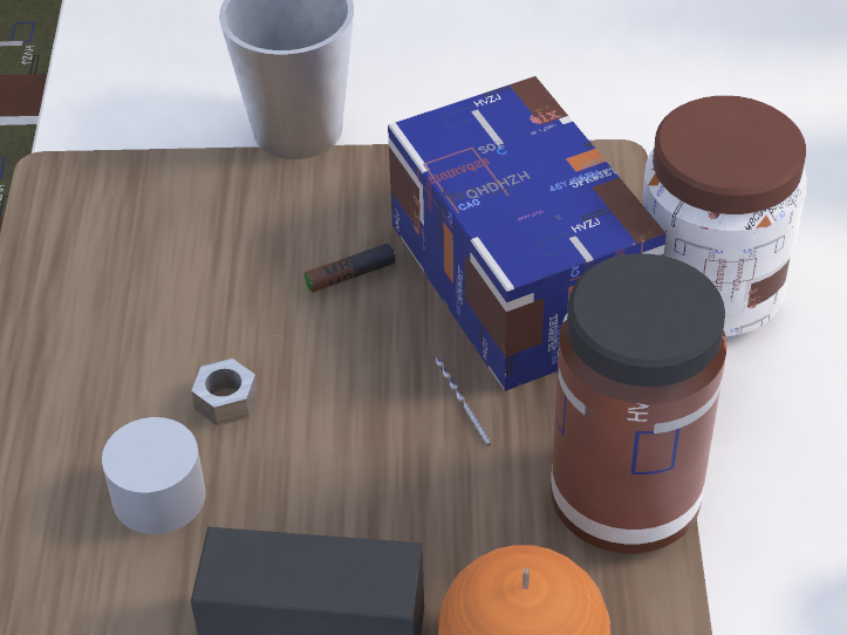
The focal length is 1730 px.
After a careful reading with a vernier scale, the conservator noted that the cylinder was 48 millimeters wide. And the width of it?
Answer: 48 millimeters.
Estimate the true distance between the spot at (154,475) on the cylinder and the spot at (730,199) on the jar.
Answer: 329 millimeters.
